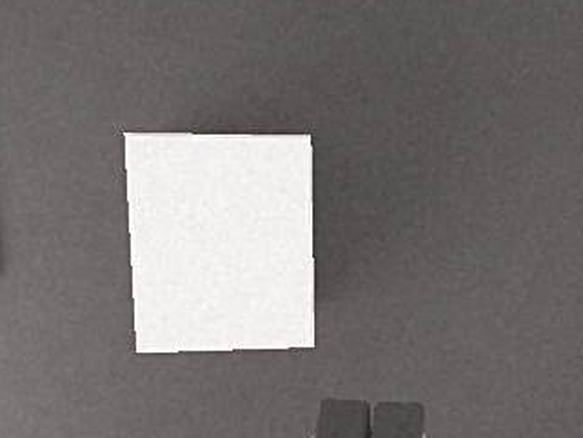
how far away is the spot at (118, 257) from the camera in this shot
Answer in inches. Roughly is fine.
13 in
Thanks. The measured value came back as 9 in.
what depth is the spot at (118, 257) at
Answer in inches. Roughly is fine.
9 in
